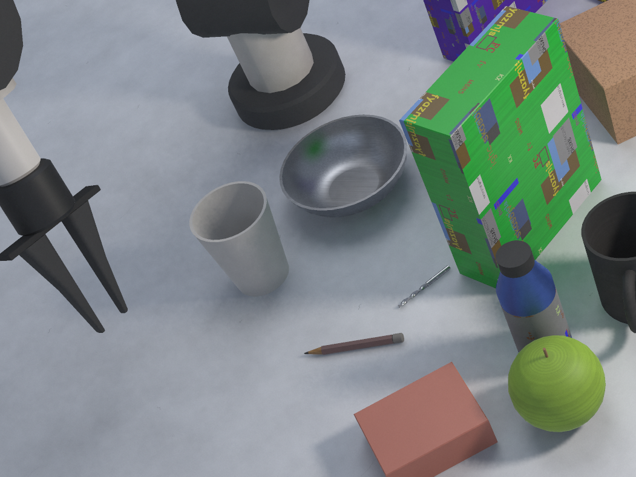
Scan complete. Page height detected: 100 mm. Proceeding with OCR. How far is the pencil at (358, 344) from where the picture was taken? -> 1265 mm
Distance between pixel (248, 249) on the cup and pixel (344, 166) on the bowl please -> 193 mm
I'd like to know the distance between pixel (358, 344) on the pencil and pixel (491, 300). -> 131 mm
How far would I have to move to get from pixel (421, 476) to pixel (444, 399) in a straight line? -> 68 mm
